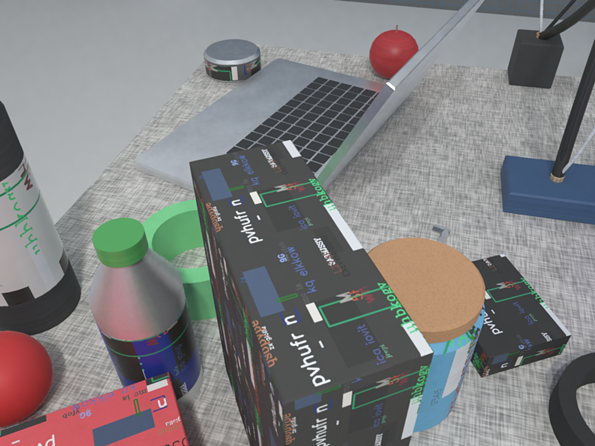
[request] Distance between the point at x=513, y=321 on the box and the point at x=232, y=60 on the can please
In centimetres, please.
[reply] The point at x=513, y=321 on the box and the point at x=232, y=60 on the can are 53.7 cm apart.
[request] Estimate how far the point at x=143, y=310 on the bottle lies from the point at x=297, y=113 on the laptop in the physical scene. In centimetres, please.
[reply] The straight-line distance between the point at x=297, y=113 on the laptop and the point at x=143, y=310 on the bottle is 43.3 cm.
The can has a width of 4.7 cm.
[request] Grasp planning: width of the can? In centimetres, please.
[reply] The true width of the can is 4.7 cm.
